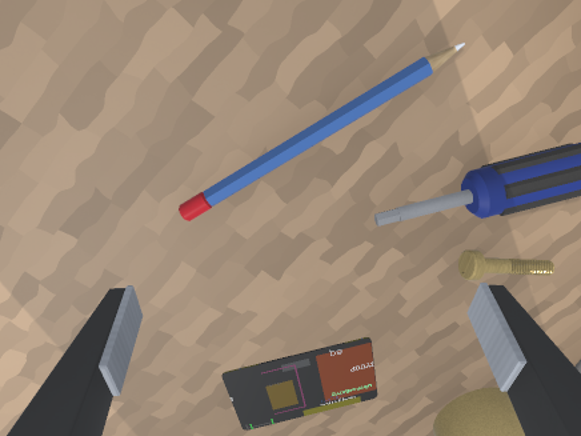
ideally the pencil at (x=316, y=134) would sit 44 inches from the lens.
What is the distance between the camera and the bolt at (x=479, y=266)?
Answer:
8.2 inches.
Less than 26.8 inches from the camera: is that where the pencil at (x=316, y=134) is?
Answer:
Yes.
